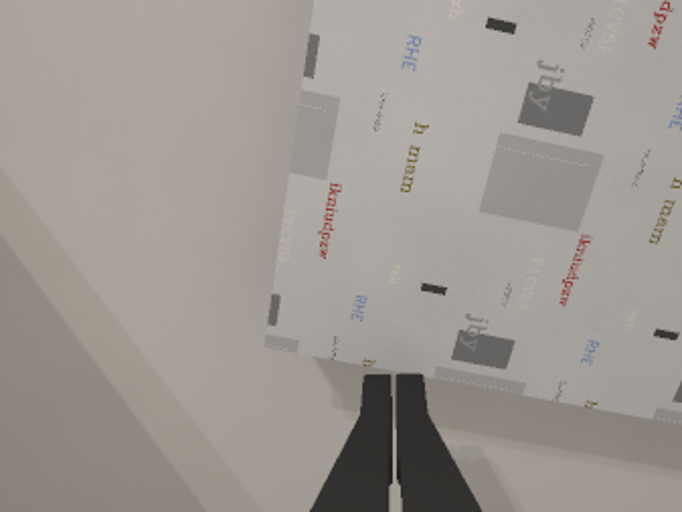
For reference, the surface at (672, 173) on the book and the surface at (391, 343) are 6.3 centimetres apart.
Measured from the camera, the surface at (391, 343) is 10.7 centimetres away.
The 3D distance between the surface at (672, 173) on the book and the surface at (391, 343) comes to 6.3 centimetres.
